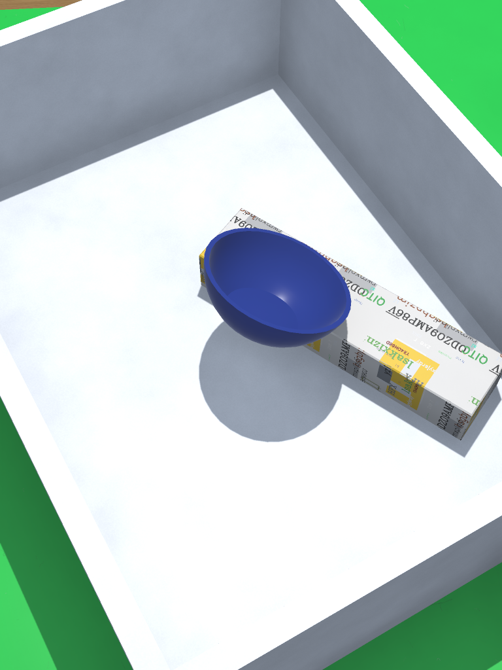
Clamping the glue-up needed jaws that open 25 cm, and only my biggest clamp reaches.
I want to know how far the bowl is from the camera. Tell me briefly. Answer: About 59 cm.
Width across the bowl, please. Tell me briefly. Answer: Something like 8.6 cm.
